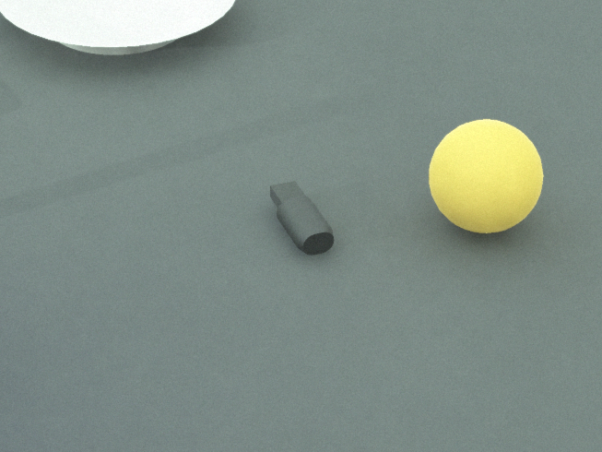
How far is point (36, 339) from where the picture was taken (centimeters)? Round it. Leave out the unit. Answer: 76
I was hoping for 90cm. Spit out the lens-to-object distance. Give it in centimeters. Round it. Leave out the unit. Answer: 76
